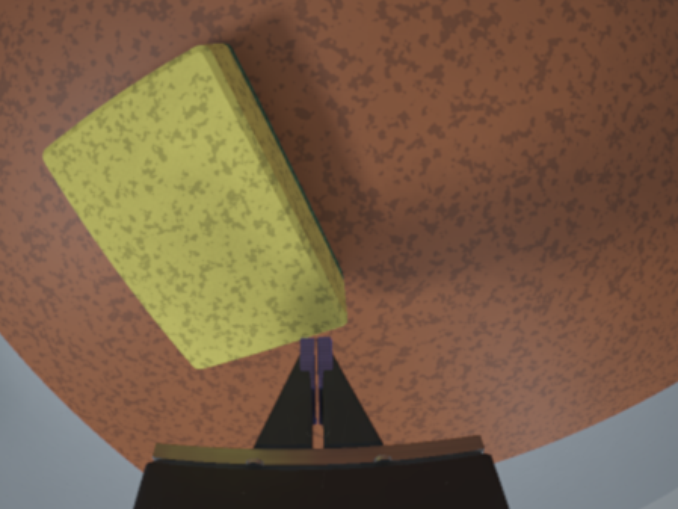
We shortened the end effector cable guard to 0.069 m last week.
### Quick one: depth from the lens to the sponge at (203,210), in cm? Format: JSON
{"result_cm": 12.1}

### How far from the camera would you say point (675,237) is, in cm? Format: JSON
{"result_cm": 17.8}

